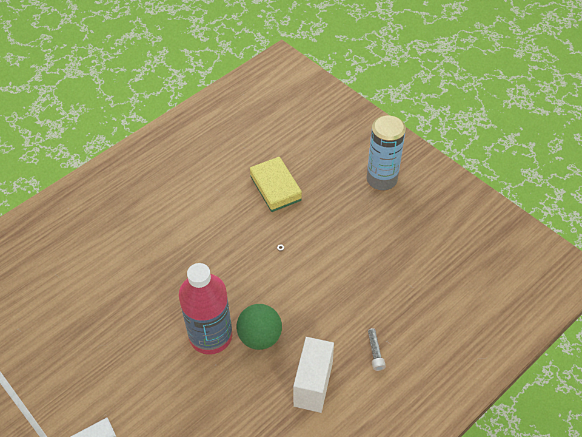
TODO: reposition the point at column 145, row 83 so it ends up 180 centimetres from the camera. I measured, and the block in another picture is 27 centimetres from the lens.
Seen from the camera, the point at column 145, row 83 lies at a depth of 251 centimetres.
